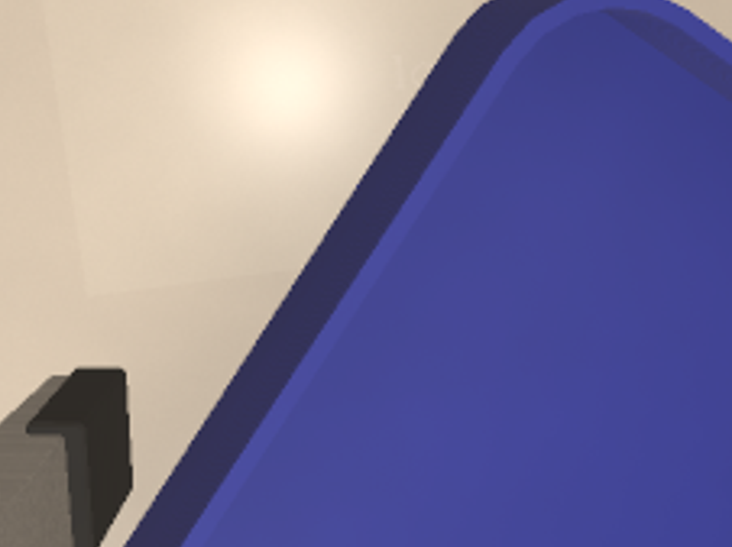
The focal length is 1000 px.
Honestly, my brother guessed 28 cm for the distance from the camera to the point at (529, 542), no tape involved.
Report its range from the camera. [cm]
About 24.2 cm from the camera.
